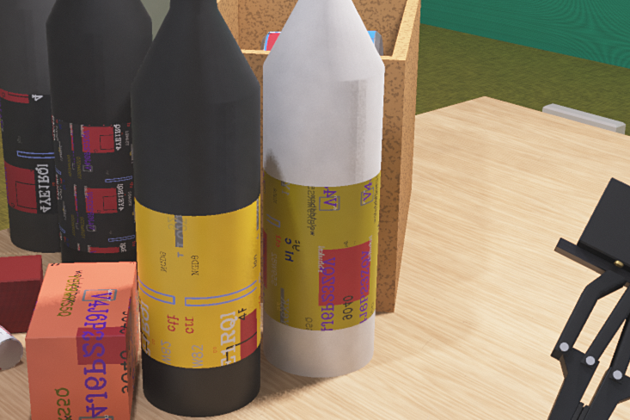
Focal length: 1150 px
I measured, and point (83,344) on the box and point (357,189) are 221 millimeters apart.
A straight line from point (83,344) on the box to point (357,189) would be 221 millimeters long.
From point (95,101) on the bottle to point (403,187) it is 280 millimeters.
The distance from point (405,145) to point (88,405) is 364 millimeters.
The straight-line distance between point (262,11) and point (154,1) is 3365 millimeters.
